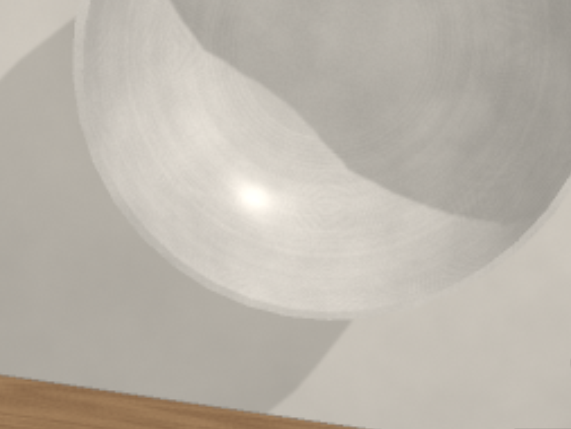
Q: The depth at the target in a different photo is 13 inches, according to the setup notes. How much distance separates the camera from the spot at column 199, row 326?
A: 14.1 inches
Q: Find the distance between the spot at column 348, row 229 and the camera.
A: 12.6 inches
